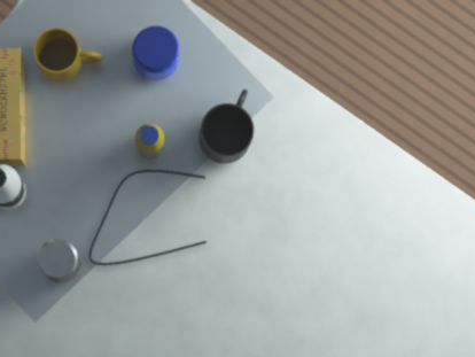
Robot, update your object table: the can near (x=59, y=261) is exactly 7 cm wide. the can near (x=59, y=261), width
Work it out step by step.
True size ≈ 7.0 cm (your figure)
There's nothing to calculate: the width is 7.0 cm.
